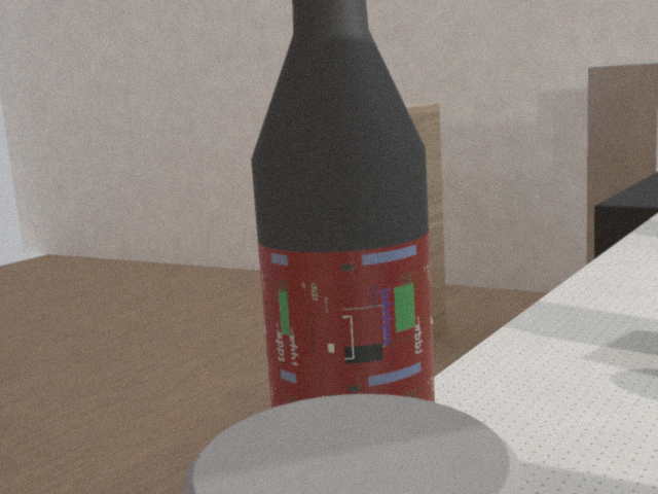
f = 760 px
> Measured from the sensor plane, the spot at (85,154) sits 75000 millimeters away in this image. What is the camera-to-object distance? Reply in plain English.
I think there's been a mix-up: it looks like 4652 millimeters, not 75000 millimeters.
